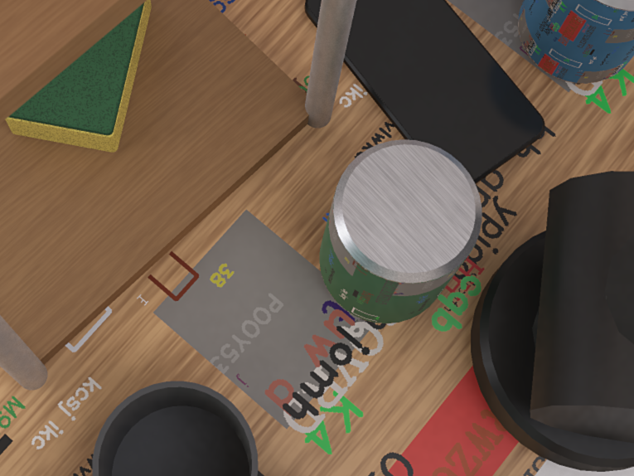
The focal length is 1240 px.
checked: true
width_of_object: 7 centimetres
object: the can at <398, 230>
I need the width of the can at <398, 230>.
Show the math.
Physical span: about 7.0 cm (your figure)
Answer: 7.0 cm
